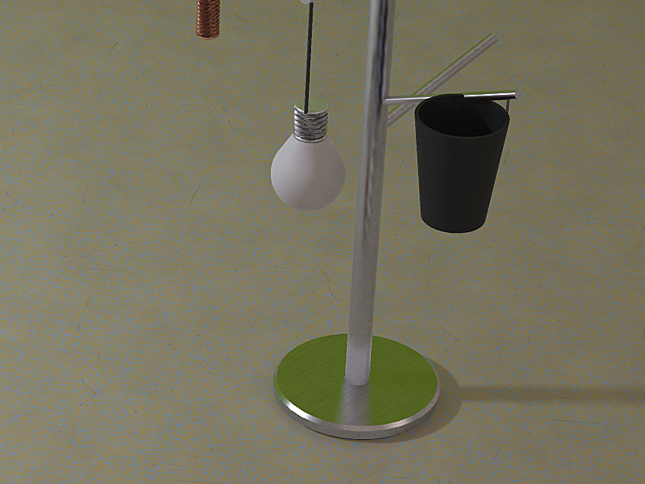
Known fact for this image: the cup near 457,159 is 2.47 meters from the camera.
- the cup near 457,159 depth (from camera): 2.47 meters.
